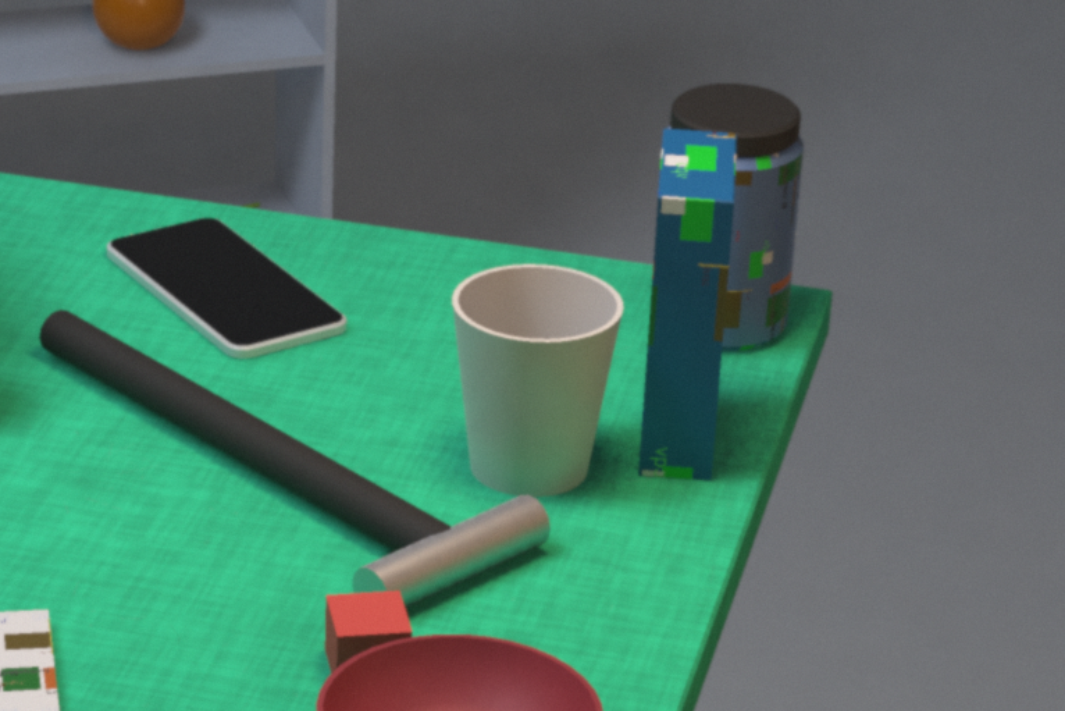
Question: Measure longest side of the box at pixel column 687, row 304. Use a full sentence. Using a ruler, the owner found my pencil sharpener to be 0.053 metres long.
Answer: The true length of the box at pixel column 687, row 304, not its pixel size, is 0.18 metres.

